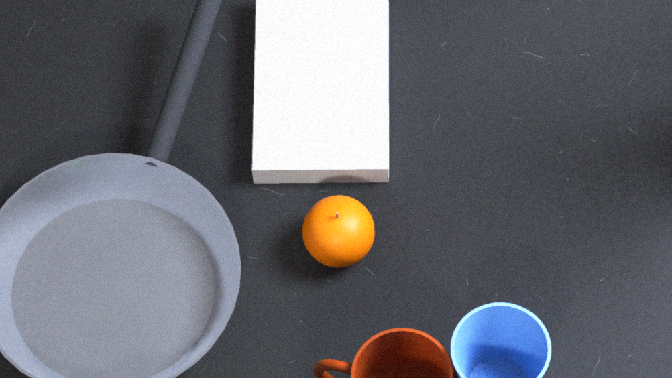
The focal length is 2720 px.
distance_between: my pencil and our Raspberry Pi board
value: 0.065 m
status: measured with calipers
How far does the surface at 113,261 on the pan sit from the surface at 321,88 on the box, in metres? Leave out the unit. 0.25
